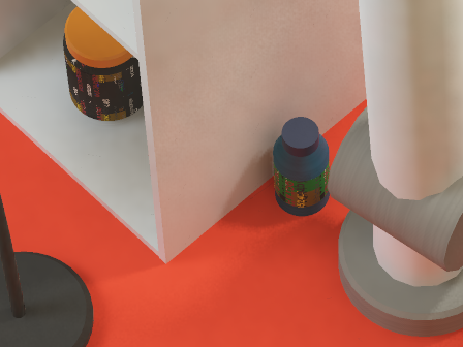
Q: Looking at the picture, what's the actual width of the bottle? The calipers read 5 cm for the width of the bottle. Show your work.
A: Physical size ≈ 5.0 cm (given)
No estimate is needed, so the answer is 5.0 cm.
